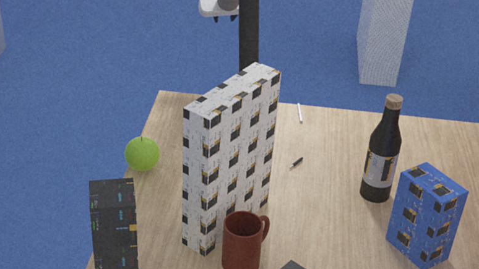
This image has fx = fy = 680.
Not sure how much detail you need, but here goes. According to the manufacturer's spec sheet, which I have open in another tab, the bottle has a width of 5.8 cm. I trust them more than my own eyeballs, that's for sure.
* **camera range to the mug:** 115.9 cm
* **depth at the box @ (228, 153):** 116 cm
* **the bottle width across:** 5.8 cm
